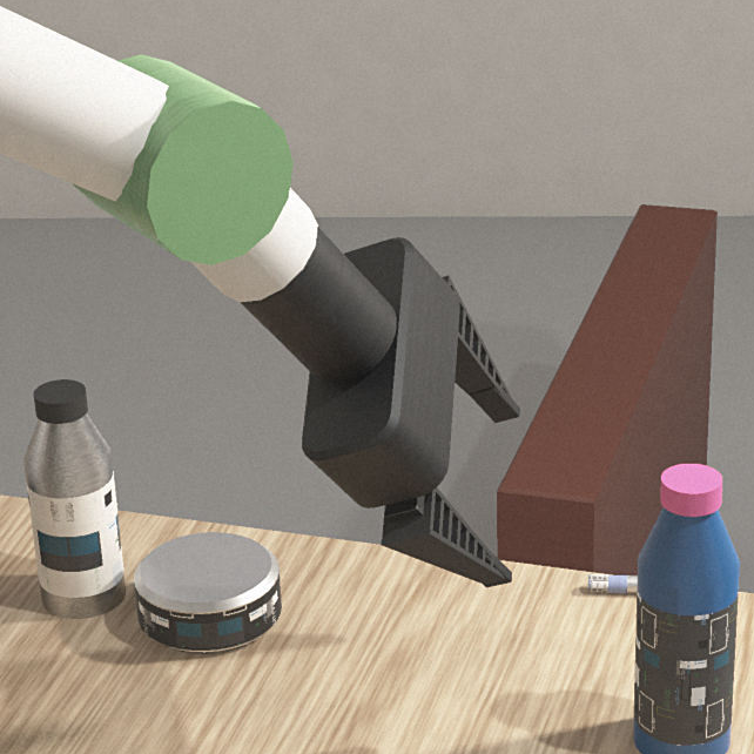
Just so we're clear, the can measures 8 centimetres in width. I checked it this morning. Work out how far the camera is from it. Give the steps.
Actual span = 8.0 cm (your figure)
Edges: (135, 598), (280, 587)
Apparent span = sqrt((280 - 135)^2 + (598 - 587)^2) = 145 px
Focal length ≈ 2180 px
Distance = focal length * actual span / apparent span = 2180 * 8.0 / 145 = 120.3 cm
